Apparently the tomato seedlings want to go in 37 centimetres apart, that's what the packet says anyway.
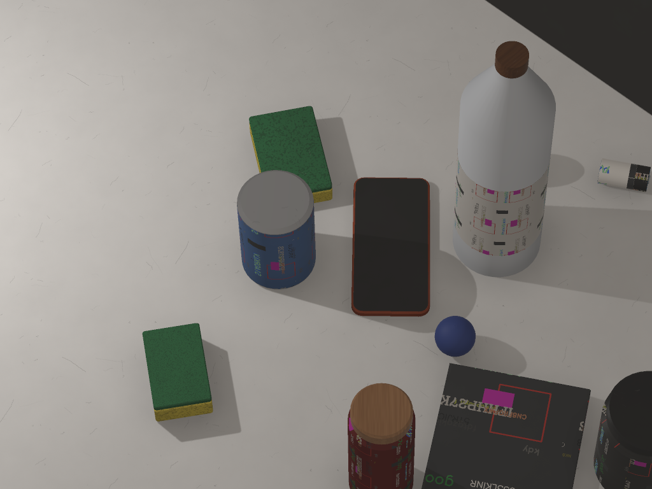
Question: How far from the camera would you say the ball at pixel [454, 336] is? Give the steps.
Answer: True size: about 3.9 cm
Edges: (435, 336), (475, 336)
Apparent size = 475 - 435 = 40 px
Focal length: about 2360 px
Distance = focal length * true size / apparent size = 2360 * 3.9 / 40 = 230.1 cm
